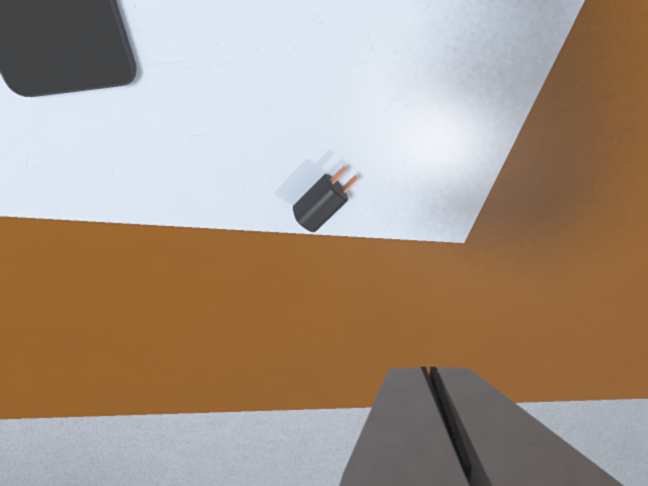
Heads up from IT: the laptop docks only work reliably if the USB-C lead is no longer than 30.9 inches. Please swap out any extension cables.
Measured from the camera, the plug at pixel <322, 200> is 13.8 inches away.
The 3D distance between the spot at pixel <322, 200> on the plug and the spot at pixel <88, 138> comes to 6.5 inches.
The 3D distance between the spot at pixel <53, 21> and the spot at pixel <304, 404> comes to 18.1 inches.
